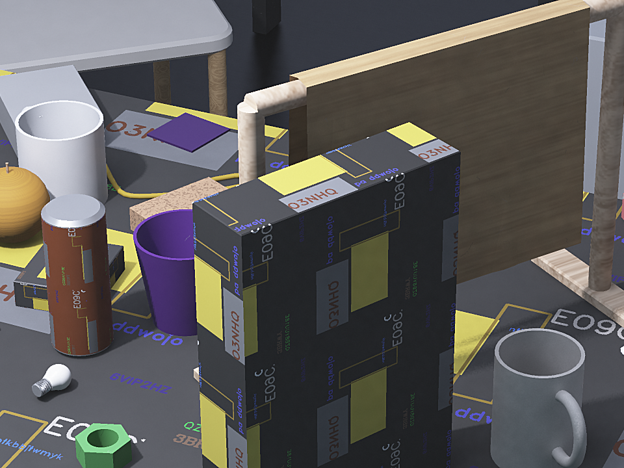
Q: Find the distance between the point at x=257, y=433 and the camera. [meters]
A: Approx. 1.52 metres
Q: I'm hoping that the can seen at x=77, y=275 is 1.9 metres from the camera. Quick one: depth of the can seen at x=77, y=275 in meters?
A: Approx. 1.78 metres
